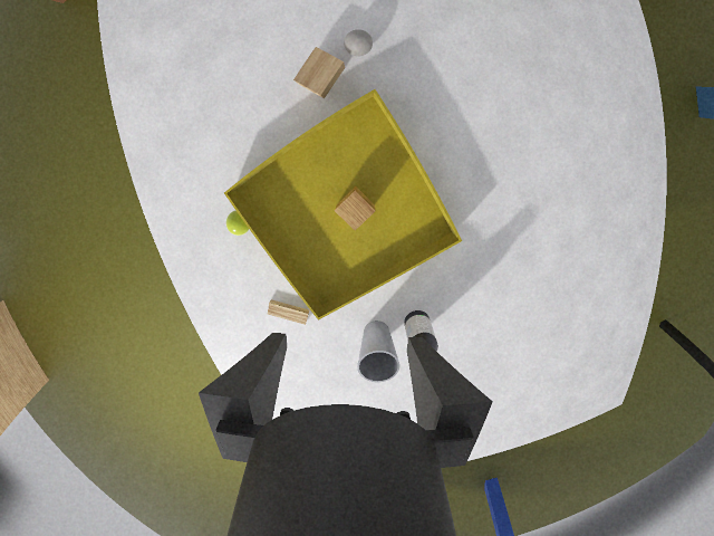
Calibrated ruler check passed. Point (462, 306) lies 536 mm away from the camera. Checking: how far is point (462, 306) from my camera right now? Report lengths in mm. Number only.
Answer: 536
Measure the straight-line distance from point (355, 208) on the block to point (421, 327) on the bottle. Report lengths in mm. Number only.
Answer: 213
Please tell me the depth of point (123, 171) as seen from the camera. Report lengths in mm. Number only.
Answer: 1095
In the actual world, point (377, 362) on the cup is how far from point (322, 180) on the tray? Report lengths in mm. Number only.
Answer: 305
